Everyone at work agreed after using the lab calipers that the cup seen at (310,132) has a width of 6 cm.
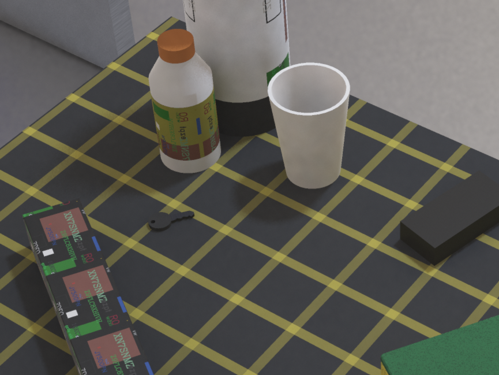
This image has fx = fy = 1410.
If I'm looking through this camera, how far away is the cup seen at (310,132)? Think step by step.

True size = 6.0 cm (from the question)
Endpoints: (277, 133), (346, 117)
Size in pixels = √((346 − 277)² + (133 − 117)²) = 71 px
Depth = focal length × true size / size in pixels = 1410 × 6.0 / 71 = 119.2 cm
